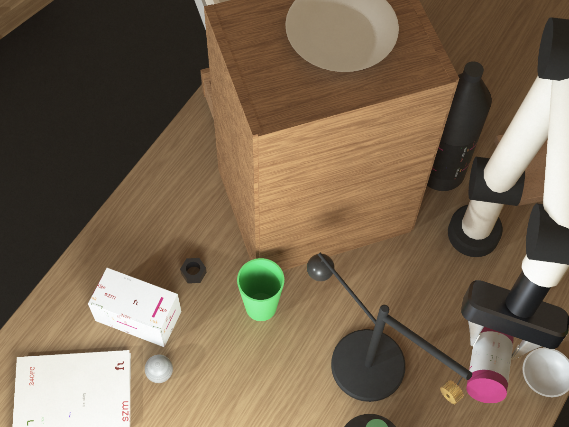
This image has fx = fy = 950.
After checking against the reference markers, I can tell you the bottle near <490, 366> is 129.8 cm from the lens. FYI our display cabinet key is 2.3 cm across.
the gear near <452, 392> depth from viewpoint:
129.7 cm
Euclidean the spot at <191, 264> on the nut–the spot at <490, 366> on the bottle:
57.1 cm
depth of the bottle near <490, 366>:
129.8 cm
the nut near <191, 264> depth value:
163.7 cm
